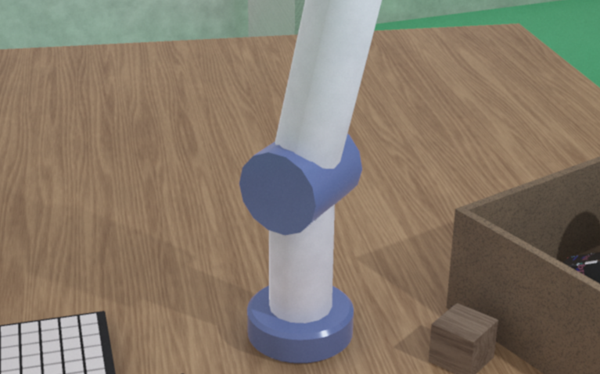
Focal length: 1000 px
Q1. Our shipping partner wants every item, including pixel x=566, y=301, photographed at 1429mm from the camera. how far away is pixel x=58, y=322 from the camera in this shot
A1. 1012mm or so.

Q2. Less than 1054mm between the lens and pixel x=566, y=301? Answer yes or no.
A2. Yes

